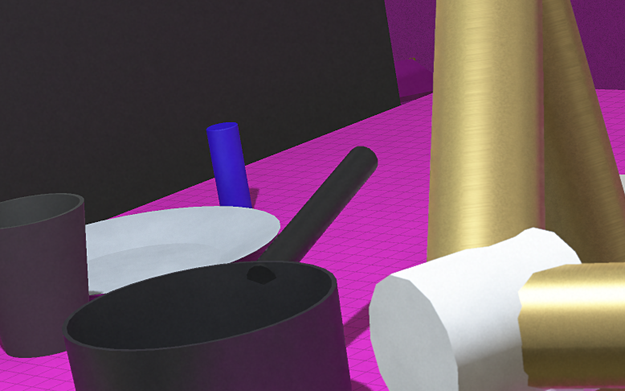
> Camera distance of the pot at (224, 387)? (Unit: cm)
About 141 cm.
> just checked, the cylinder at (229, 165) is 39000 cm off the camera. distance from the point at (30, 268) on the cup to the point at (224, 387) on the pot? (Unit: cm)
About 36.8 cm, straight-line.
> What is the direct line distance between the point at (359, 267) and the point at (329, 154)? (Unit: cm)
Roughly 39.9 cm in a straight line.
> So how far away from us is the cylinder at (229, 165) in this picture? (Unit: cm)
It looks closer to 205.8 cm, so I'd double-check that 39000 cm.
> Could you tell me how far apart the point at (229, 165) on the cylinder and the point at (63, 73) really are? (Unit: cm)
~23.5 cm
